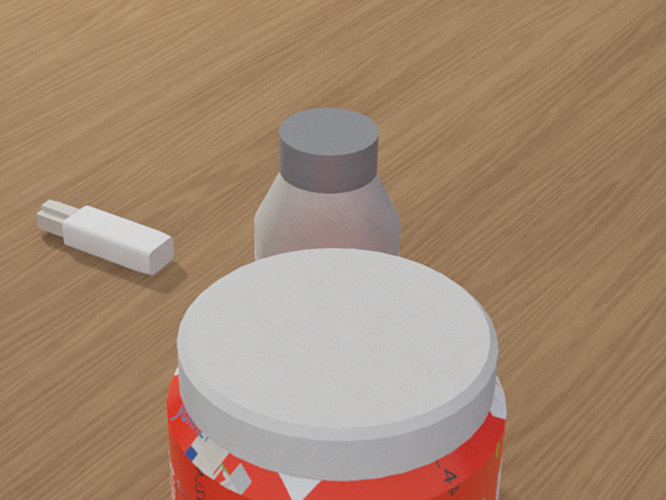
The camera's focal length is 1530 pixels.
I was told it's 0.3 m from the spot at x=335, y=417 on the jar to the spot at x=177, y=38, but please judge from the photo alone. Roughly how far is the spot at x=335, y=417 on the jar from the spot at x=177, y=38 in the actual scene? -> 0.456 m.
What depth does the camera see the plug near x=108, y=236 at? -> 0.579 m.
